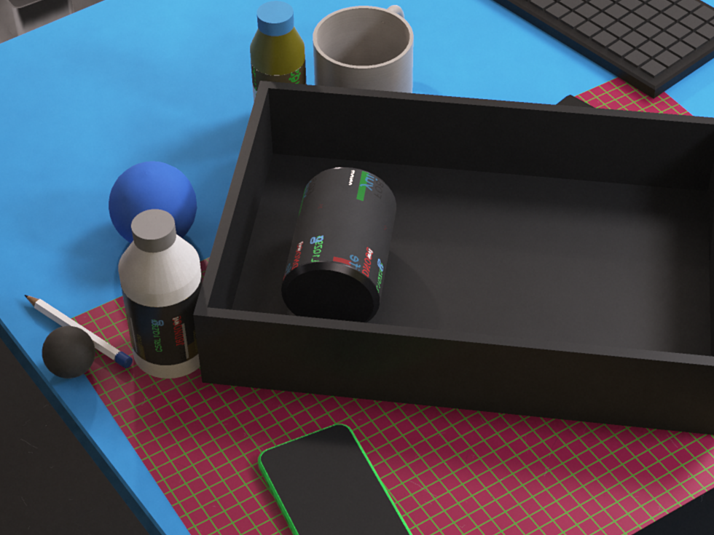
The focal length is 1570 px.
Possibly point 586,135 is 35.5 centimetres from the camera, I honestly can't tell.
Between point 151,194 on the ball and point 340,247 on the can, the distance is 16.3 centimetres.
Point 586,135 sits 126.4 centimetres from the camera.
